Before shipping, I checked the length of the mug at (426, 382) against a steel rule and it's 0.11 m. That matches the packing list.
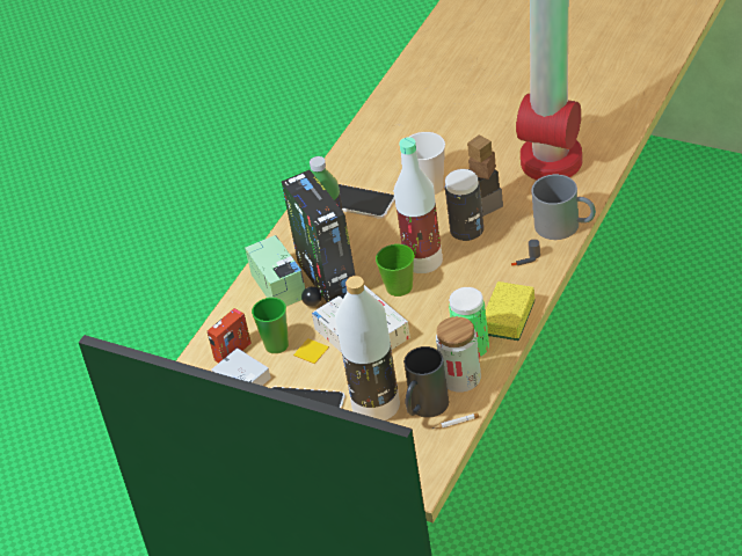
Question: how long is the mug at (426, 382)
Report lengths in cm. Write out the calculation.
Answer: Actual size ≈ 11.0 cm (given)
Answer: 11.0 cm
